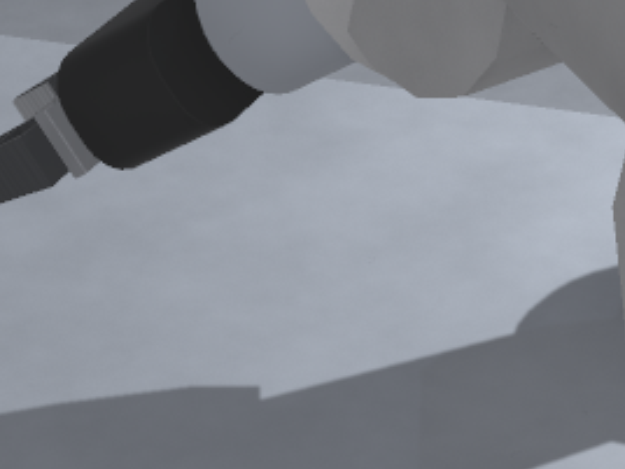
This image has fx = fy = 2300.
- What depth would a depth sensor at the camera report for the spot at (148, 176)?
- 1045 mm.
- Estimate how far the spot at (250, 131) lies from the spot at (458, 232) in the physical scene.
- 131 mm.
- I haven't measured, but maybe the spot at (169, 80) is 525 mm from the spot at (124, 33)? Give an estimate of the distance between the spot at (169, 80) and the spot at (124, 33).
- 21 mm.
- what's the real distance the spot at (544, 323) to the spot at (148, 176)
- 211 mm.
